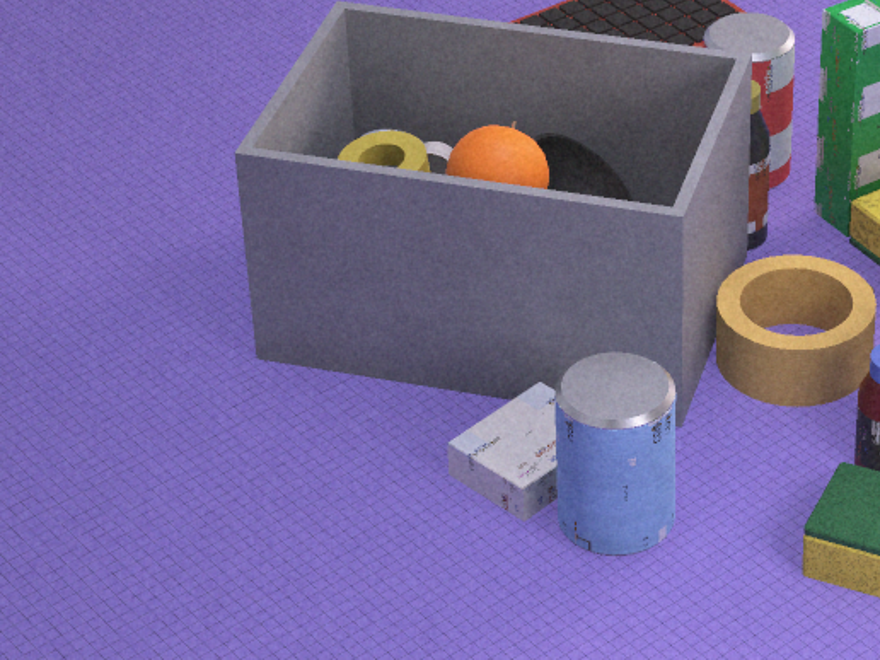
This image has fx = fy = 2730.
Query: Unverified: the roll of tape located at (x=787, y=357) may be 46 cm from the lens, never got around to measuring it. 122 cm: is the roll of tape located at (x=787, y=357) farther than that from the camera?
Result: Yes
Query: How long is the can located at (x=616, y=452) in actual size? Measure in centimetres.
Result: 13 cm
